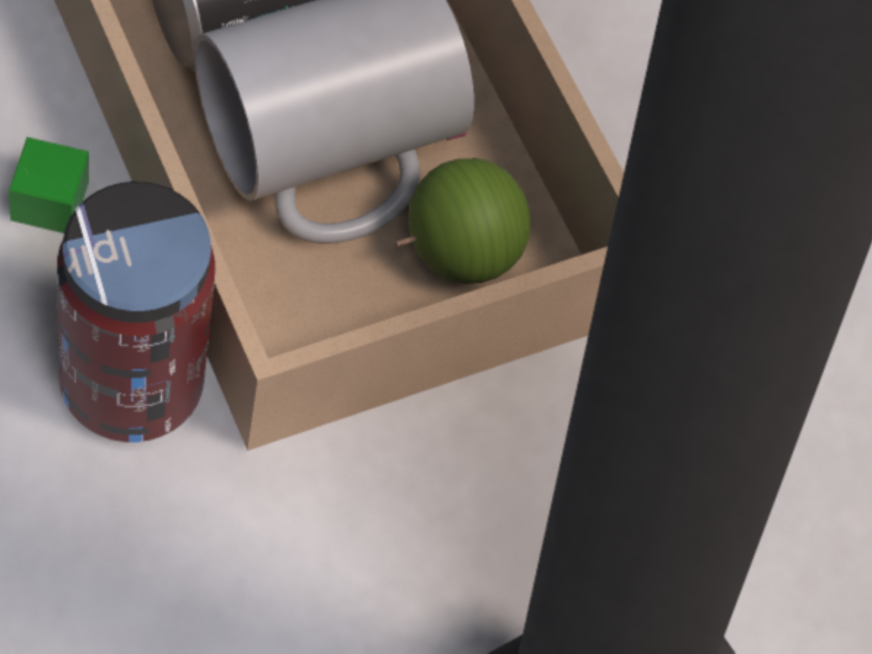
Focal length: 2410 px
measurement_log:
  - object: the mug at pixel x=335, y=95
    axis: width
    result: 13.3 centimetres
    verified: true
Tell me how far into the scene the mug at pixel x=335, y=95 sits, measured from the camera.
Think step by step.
Real size = 13.3 cm (from the question)
Endpoints: (217, 154), (471, 79)
Apparent size = sqrt((471 - 217)^2 + (154 - 79)^2) = 265 px
Depth = focal length * real size / apparent size = 2410 * 13.3 / 265 = 121.0 cm
